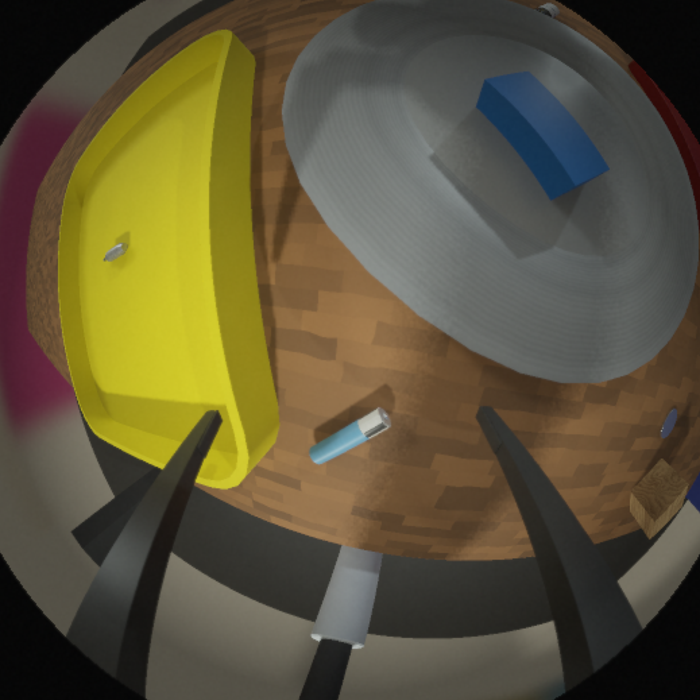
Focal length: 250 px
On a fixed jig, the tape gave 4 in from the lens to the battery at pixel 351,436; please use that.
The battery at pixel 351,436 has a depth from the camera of 4 in.
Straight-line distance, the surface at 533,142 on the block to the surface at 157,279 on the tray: 8 in.
